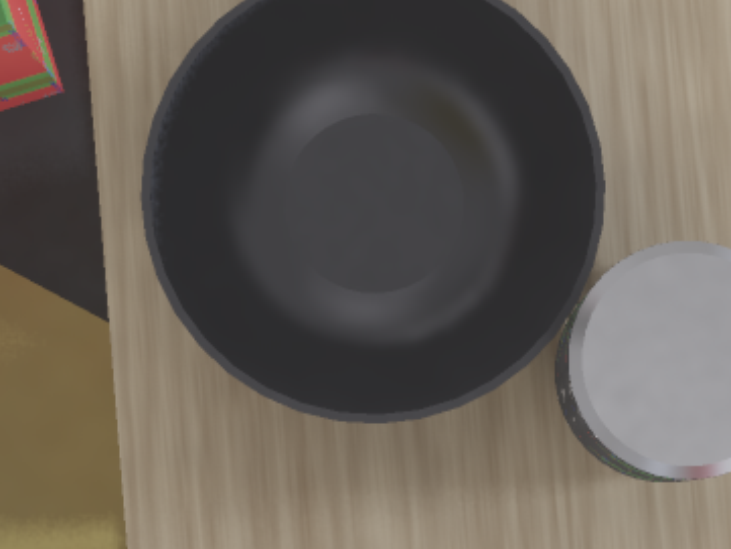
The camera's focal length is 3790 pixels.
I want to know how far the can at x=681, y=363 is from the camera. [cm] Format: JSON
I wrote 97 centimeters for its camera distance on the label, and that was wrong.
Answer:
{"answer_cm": 116.7}
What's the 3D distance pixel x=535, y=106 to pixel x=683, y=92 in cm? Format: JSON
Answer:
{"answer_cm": 5.8}
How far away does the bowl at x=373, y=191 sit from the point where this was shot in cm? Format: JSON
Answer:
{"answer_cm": 127.7}
